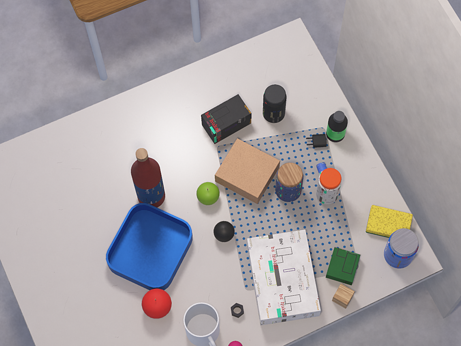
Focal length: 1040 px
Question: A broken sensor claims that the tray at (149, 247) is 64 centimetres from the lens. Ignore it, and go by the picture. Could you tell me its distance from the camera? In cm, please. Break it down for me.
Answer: Physical size ≈ 19.6 cm
Edges: (118, 230), (181, 263)
Size in the image = √((181 − 118)² + (263 − 230)²) = 71 px
Depth = focal length × physical size / size in the image = 1040 × 19.6 / 71 = 287.1 cm
